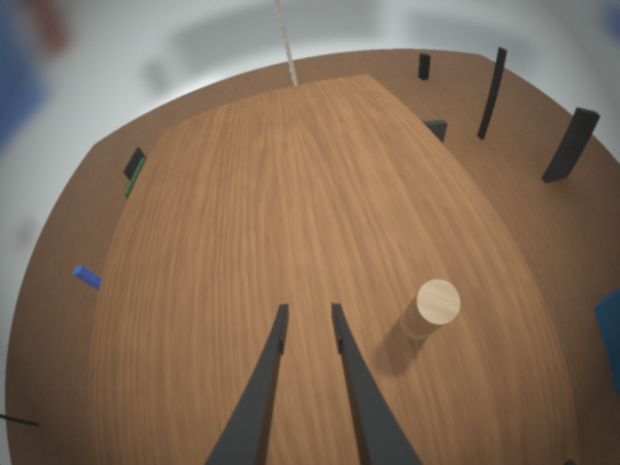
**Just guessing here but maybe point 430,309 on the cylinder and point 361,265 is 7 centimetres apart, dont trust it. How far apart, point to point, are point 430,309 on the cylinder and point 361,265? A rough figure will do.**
10 centimetres

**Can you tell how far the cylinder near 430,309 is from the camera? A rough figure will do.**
14 centimetres

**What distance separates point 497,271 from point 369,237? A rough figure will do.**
15 centimetres

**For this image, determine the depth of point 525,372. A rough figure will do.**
14 centimetres

